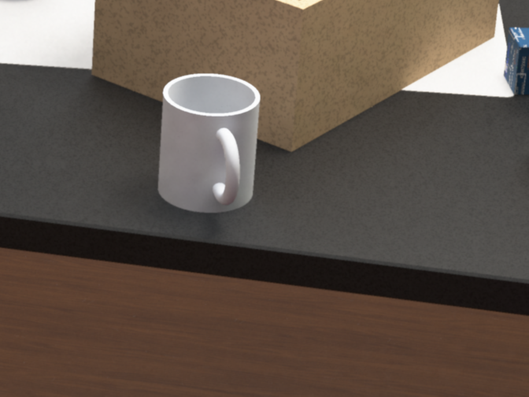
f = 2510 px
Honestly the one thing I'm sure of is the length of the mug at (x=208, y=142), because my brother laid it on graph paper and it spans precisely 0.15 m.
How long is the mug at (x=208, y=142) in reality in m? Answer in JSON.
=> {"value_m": 0.15}
